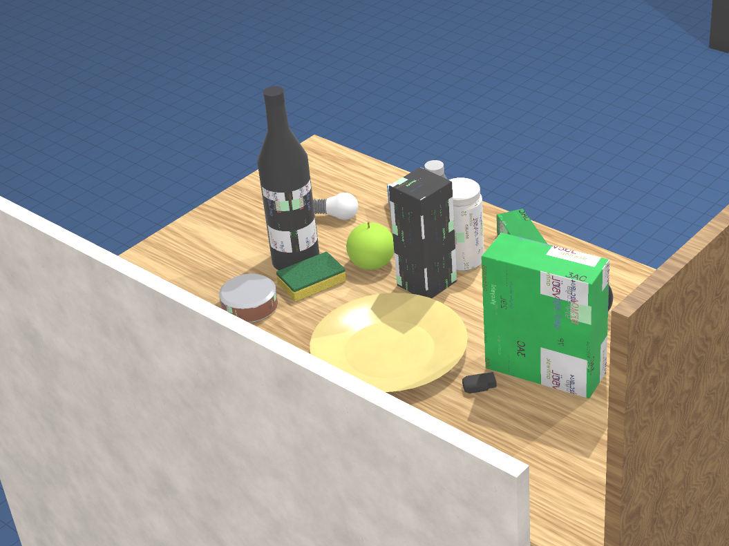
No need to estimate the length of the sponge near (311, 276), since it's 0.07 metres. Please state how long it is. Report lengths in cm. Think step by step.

True size ≈ 7.0 cm (from the question)
No estimate is needed, so the answer is 7.0 cm.
